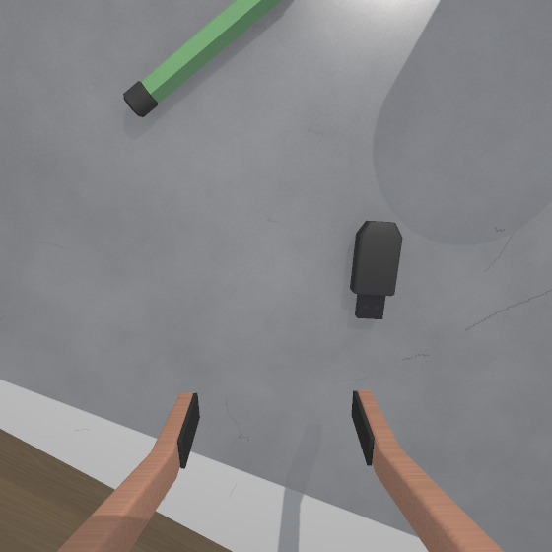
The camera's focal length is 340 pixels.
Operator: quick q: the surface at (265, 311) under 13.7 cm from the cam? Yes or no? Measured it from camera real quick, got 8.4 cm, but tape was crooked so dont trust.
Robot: no
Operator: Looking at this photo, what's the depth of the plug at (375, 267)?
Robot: 14.7 cm
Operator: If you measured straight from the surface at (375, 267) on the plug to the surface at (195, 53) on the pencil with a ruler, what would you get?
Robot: 11.1 cm
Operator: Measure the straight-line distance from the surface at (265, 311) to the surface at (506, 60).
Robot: 14.5 cm
